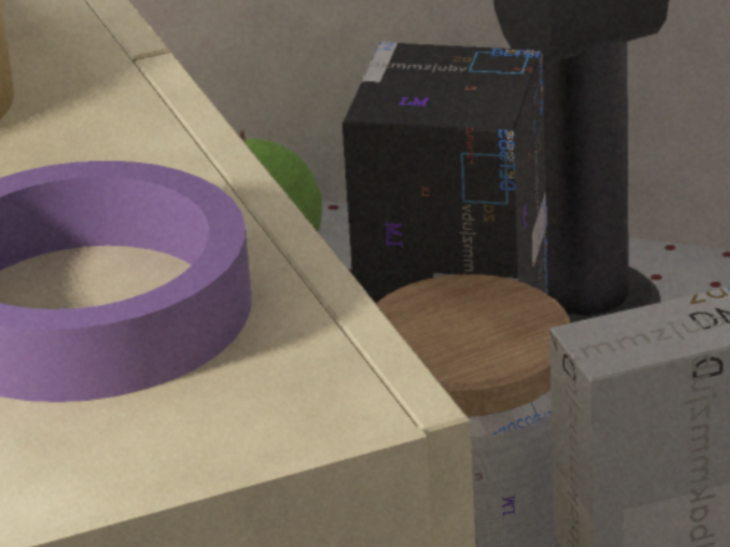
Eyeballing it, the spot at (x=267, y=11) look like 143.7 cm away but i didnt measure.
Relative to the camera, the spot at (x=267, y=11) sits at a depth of 136.6 cm.
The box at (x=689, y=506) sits 96.1 cm from the camera.
